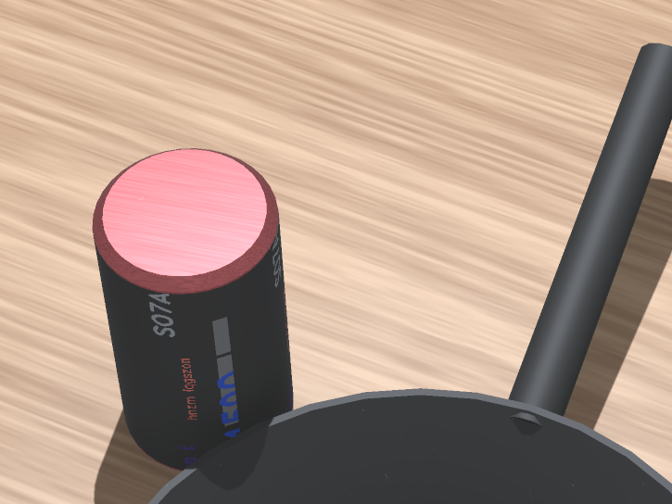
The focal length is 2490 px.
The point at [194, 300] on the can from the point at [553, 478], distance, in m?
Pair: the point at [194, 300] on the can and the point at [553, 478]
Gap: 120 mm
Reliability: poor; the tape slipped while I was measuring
0.156 m
